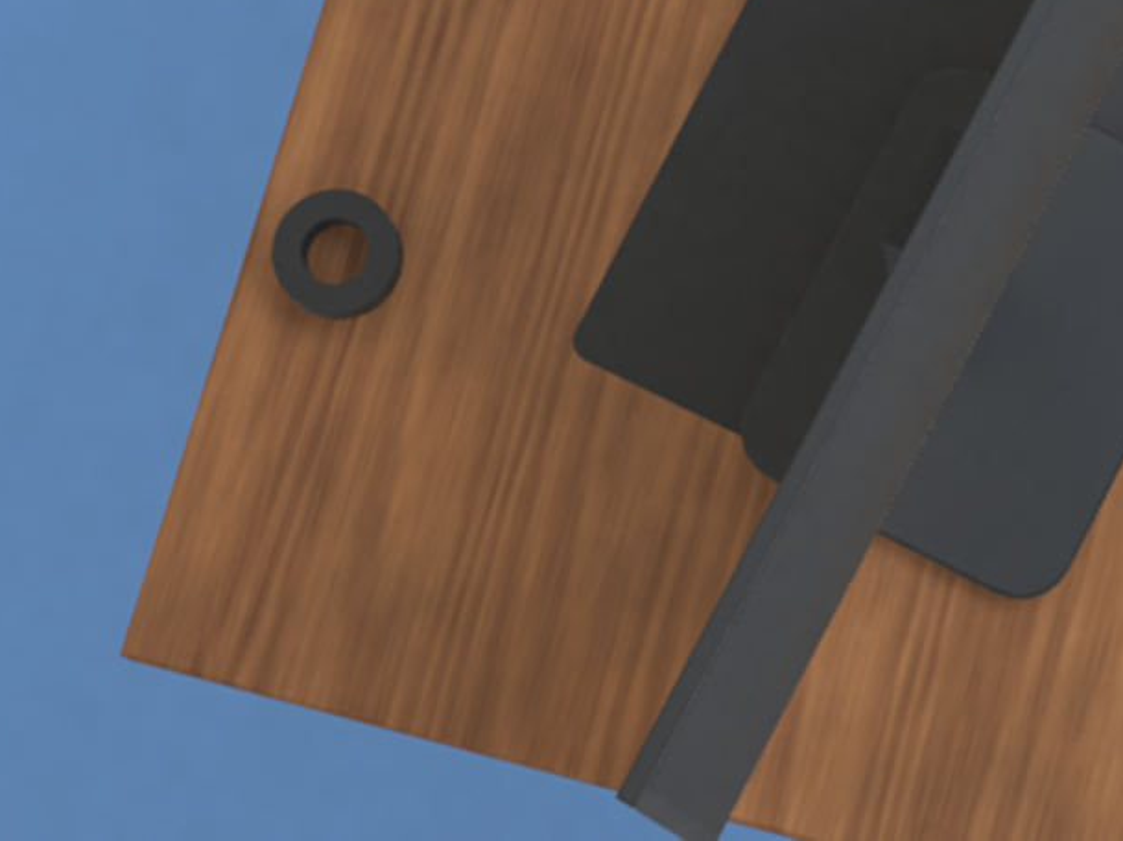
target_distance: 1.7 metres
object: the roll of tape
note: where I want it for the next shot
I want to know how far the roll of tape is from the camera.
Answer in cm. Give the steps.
Actual size ≈ 6.3 cm
Edges: (291, 207), (384, 300)
Apparent size = √((384 - 291)² + (300 - 207)²) = 132 px
Focal length ≈ 4270 px
Depth = focal length · actual size / apparent size = 4270 · 6.3 / 132 = 203.8 cm
